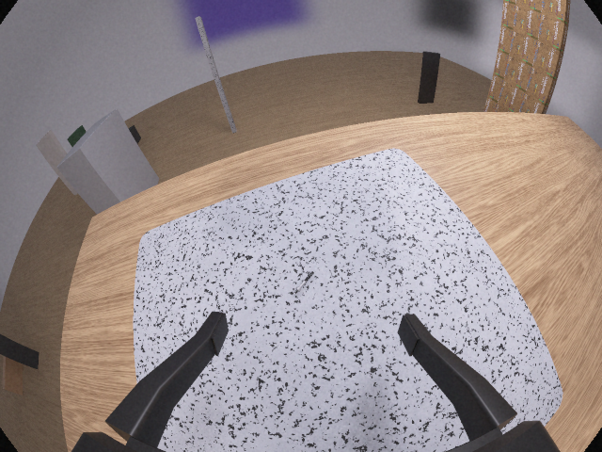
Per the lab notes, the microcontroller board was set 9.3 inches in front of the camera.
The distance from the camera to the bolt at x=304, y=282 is 7.5 inches.
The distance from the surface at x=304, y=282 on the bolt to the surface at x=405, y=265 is 3.7 inches.
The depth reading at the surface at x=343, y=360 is 5.9 inches.
